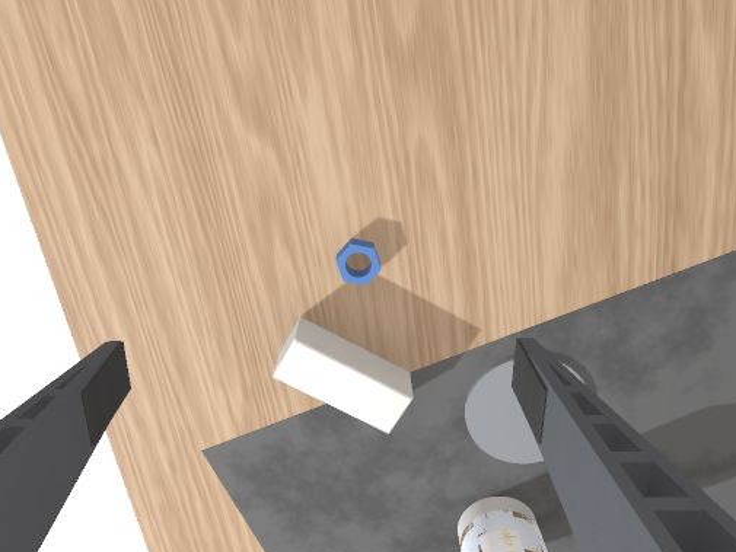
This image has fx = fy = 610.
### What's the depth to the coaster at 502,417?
43.7 centimeters.

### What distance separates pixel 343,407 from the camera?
39.7 centimeters.

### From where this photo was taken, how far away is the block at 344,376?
38.9 centimeters.

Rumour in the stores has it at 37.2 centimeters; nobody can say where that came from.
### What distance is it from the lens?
38.9 centimeters.

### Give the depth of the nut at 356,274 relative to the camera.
39.5 centimeters.

